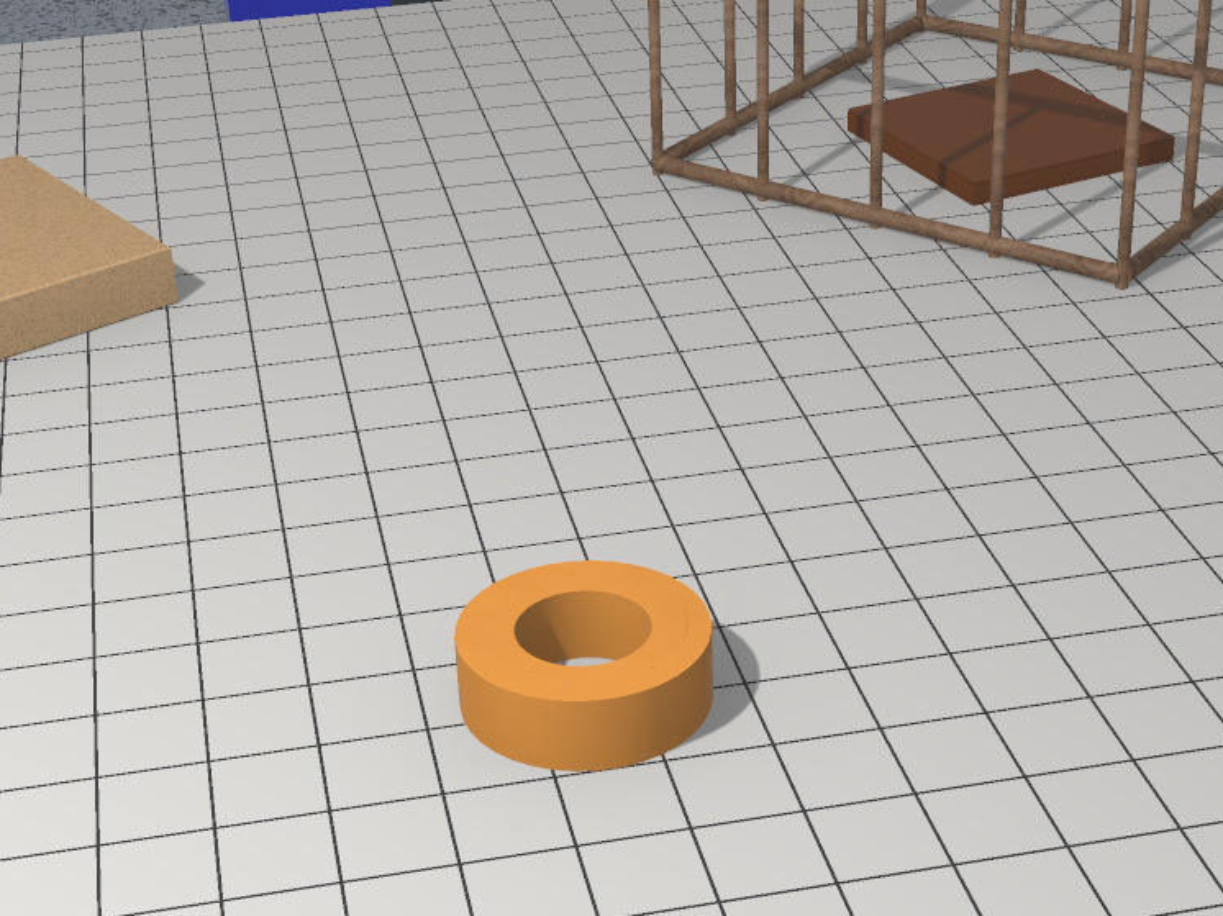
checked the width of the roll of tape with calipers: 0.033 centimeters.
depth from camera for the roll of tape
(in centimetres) 51.6 centimeters
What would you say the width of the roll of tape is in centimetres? Roughly 5.8 centimeters. The 0.033 centimeters figure must have the wrong number or unit.
